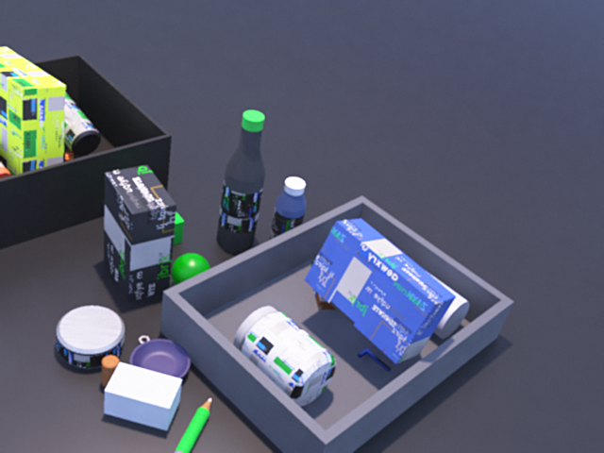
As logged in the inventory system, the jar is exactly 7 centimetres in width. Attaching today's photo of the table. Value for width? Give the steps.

True size ≈ 7.0 cm, as given
There's nothing to calculate: the width is 7.0 cm.
